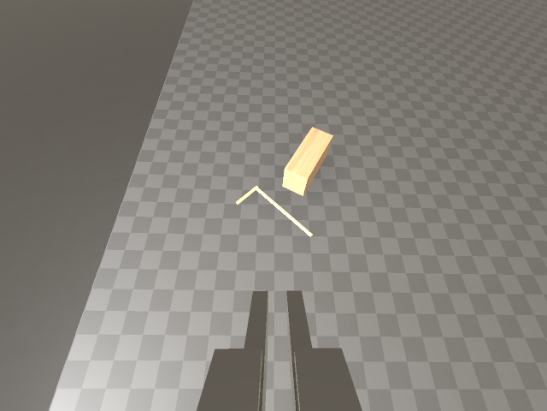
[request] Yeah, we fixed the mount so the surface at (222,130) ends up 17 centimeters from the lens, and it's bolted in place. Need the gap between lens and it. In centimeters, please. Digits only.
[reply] 17
